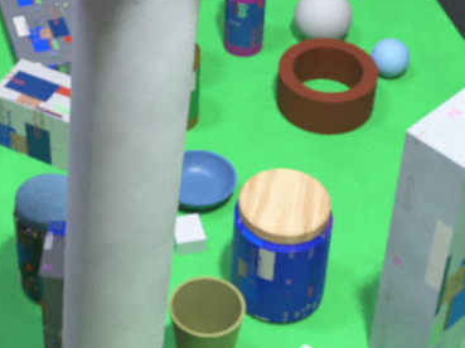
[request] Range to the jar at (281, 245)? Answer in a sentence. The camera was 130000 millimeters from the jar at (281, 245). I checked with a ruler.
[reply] That 130000 millimeters doesn't fit this picture. I'd estimate 1116 millimeters.
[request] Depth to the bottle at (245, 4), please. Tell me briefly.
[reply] 1428 millimeters.
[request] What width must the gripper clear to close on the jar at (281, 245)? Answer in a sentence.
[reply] I'd estimate 86 millimeters.
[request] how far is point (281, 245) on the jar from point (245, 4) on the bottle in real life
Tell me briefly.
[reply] About 384 millimeters.
